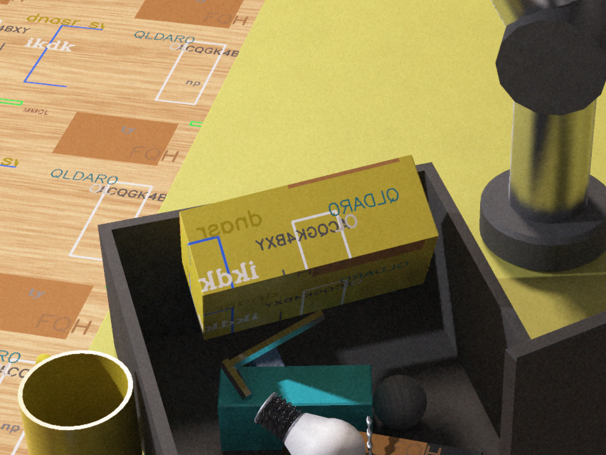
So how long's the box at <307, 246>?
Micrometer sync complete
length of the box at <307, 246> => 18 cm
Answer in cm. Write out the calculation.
Physical size = 18.0 cm (given)
So the length is 18.0 cm.
